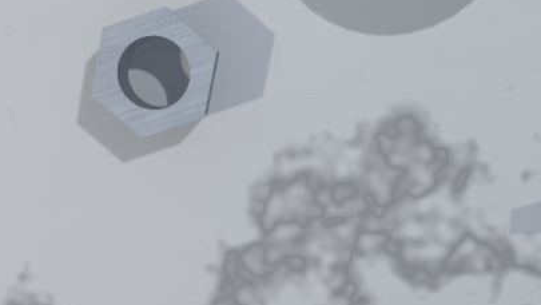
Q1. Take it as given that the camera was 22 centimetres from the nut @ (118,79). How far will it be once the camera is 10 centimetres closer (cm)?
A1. 12

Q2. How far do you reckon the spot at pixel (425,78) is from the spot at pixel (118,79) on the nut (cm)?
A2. 11

